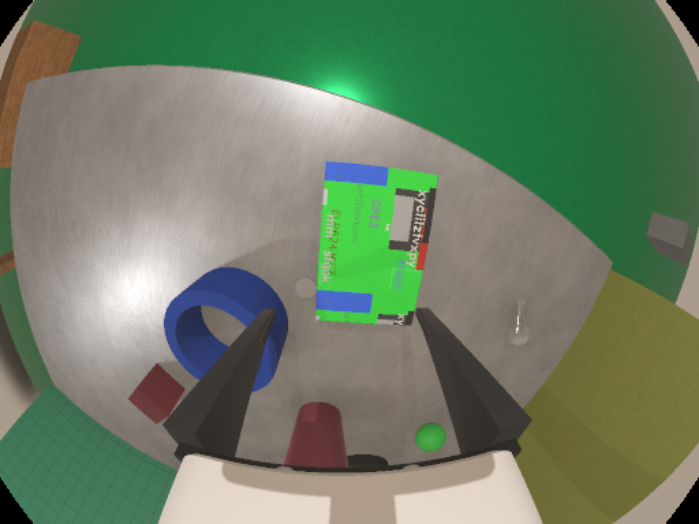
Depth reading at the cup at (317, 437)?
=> 7.9 in.
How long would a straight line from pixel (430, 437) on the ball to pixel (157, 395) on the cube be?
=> 12.7 in.
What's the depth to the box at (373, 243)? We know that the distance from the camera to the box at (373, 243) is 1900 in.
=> Roughly 6.9 in. The 1900 in figure must have the wrong number or unit.
